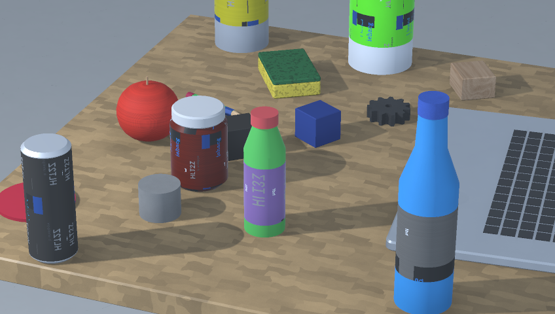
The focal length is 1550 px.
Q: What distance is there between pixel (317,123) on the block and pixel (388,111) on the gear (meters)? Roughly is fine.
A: The distance from pixel (317,123) on the block to pixel (388,111) on the gear is 0.1 metres.
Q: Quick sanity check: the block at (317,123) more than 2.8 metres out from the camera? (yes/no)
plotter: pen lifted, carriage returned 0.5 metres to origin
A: no
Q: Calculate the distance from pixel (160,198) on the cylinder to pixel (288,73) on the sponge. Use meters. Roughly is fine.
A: A string stretched from pixel (160,198) on the cylinder to pixel (288,73) on the sponge would measure 0.4 metres.
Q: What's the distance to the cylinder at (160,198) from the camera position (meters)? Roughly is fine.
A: The cylinder at (160,198) has a depth from the camera of 1.7 metres.
